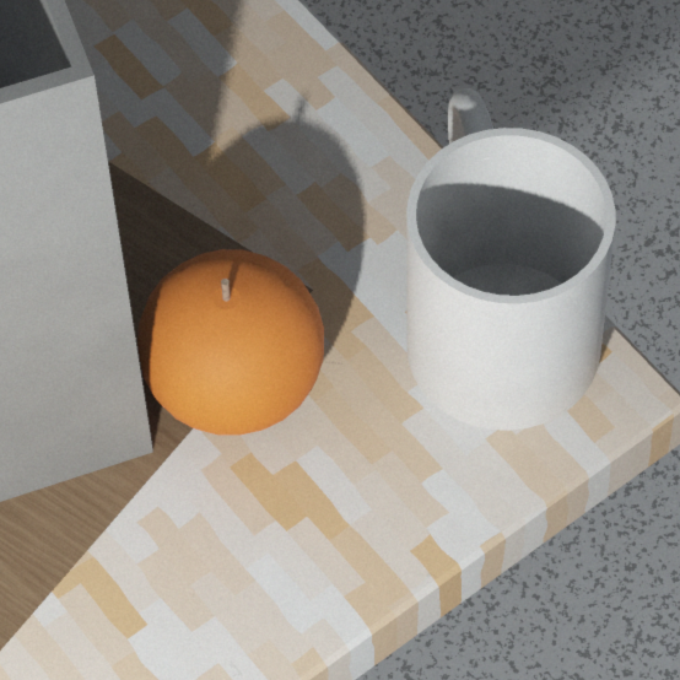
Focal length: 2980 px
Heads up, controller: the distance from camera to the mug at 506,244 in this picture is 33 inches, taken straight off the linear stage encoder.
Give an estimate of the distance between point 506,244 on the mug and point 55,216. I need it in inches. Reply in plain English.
6.8 inches

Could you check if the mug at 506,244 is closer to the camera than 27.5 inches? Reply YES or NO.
NO

